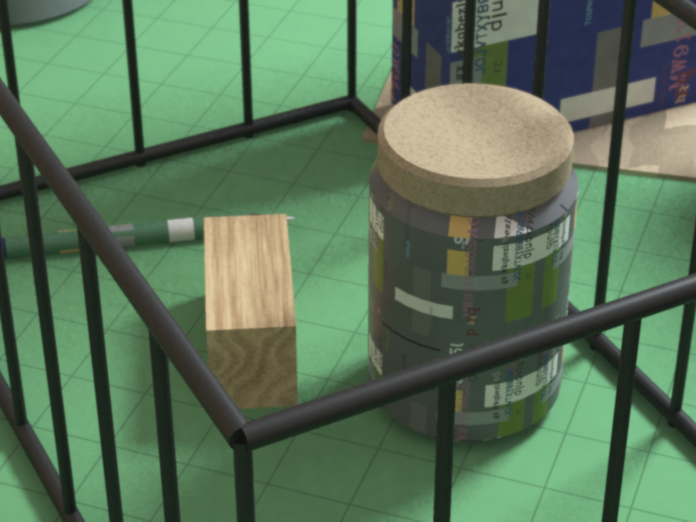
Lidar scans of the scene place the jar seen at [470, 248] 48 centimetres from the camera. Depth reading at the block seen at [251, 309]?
53 centimetres
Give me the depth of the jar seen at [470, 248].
48 centimetres
